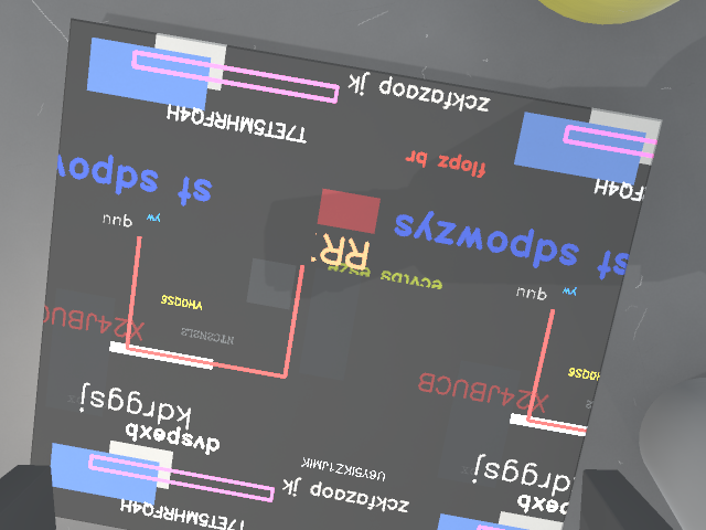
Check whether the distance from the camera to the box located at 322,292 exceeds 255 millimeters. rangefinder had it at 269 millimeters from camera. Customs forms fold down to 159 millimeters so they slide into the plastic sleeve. Yes
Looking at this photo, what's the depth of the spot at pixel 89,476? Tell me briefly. Depth: 288 millimeters.
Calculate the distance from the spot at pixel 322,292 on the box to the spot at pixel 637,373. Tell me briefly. Straight line: 149 millimeters.
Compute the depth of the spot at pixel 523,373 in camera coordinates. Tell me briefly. It's 270 millimeters away.
